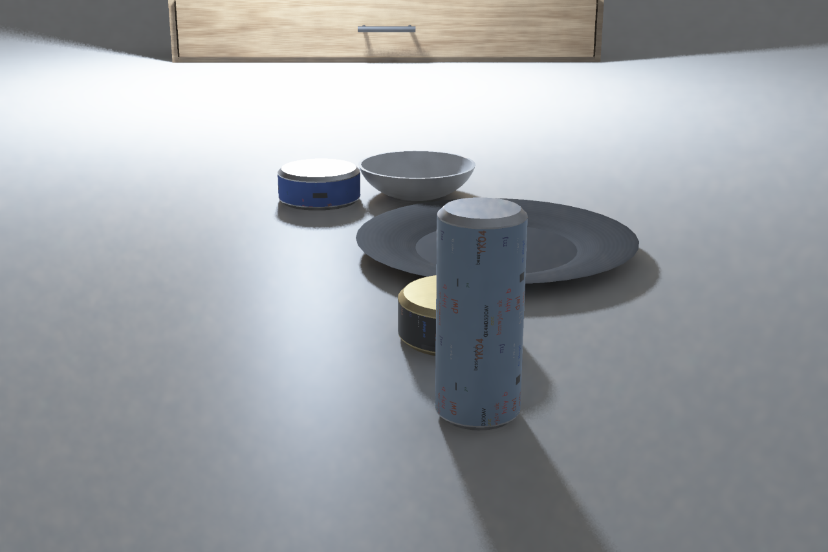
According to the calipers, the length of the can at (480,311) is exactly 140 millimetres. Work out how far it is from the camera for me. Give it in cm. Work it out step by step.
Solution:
Actual size = 14.0 cm (given)
Edge pixels: (480, 430), (482, 197)
Size in the image = √((482 - 480)² + (430 - 197)²) = 233 px
Focal length ≈ 1110 px
Depth = focal length · actual size / size in the image = 1110 · 14.0 / 233 = 66.7 cm
